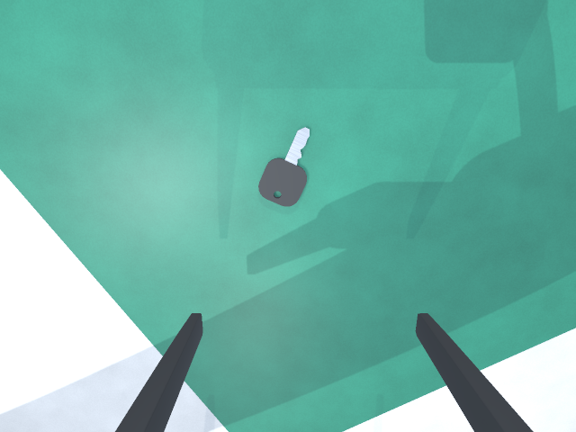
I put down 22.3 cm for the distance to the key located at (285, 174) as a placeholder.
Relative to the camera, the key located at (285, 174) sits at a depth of 16.6 cm.
